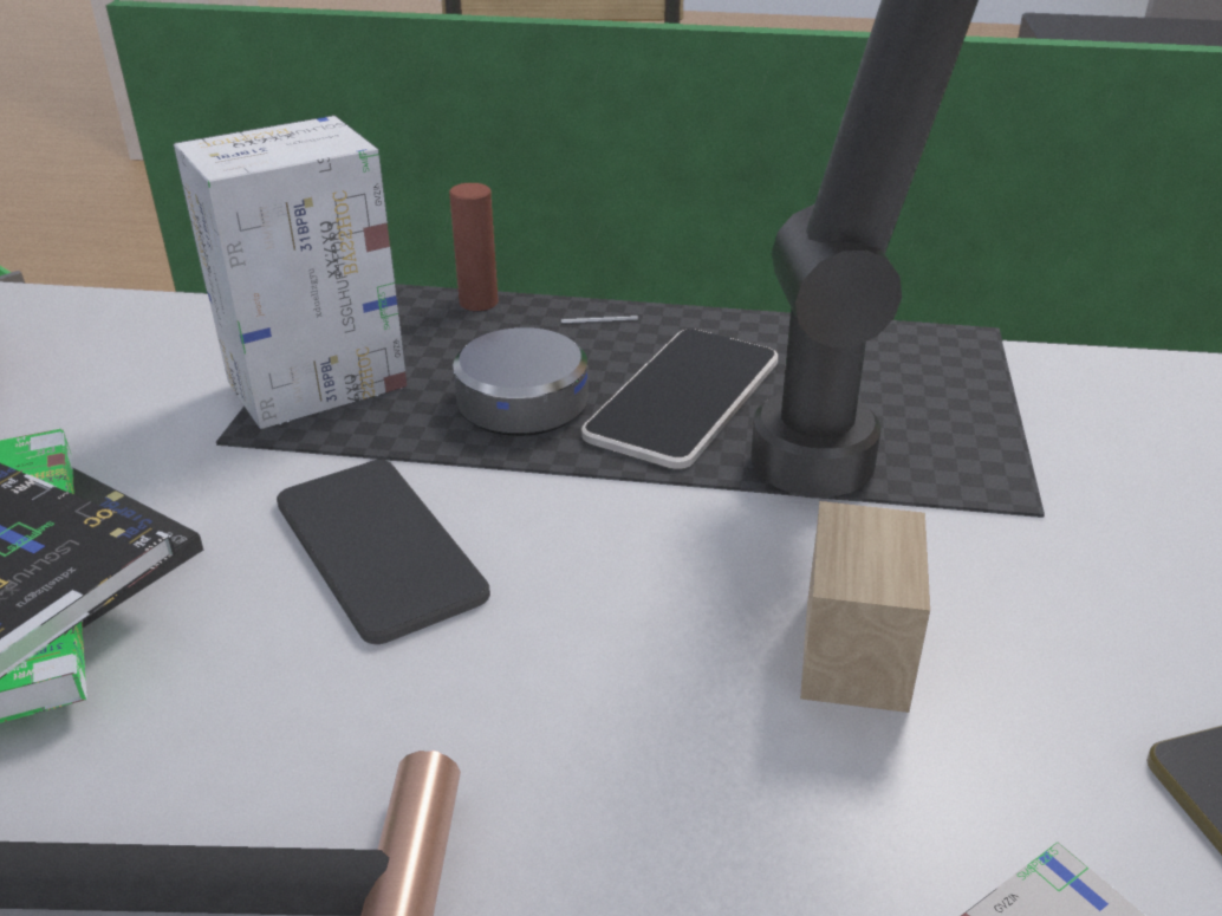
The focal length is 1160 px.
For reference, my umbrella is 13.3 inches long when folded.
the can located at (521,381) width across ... 3.2 inches
